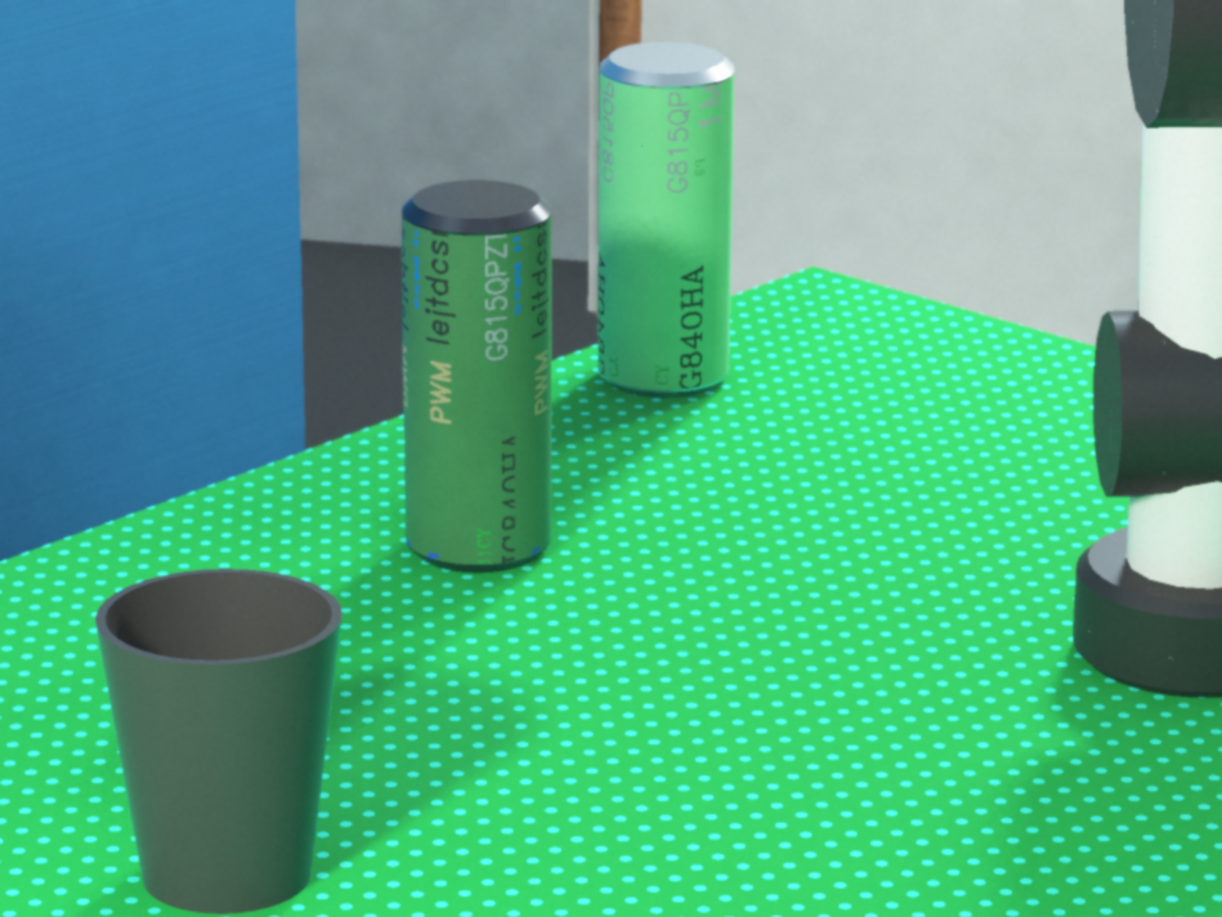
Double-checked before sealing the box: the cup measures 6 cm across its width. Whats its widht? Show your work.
Physical size = 6.0 cm (your figure)
So the width is 6.0 cm.
